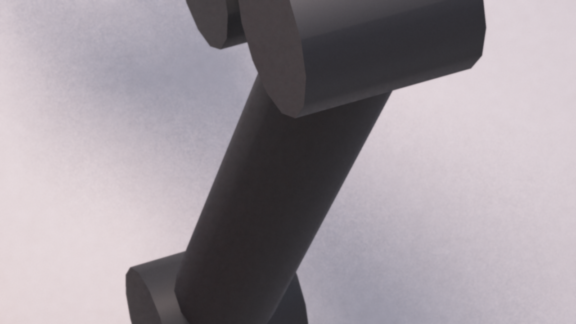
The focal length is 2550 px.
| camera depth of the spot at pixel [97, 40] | 67.5 inches |
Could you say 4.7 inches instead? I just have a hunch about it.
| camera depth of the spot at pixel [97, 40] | 67.5 inches |
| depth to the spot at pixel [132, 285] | 58.1 inches |
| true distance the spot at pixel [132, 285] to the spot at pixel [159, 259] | 0.9 inches |
